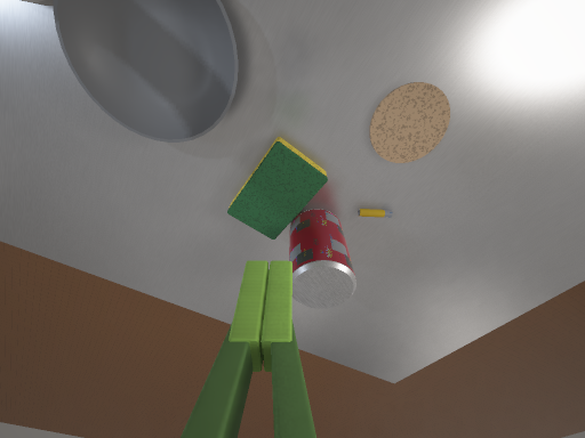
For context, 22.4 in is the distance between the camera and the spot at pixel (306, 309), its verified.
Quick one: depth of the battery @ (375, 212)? 16.2 in
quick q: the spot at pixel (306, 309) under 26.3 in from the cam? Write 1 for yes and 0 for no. 1
